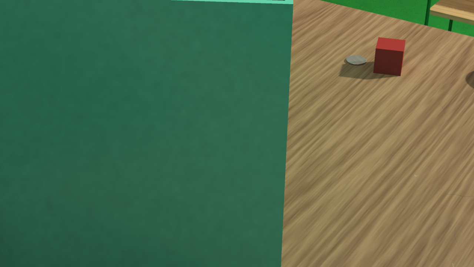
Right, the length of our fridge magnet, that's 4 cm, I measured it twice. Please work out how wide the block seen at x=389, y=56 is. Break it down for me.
Distance from the camera ~ 88.2 cm
Edge pixels: (375, 54), (402, 58)
Apparent span = sqrt((402 - 375)**2 + (58 - 54)**2) = 27 px
Focal length ~ 850 px
Physical span = distance from the camera * apparent span / focal length = 88.2 * 27 / 850 = 2.8 cm
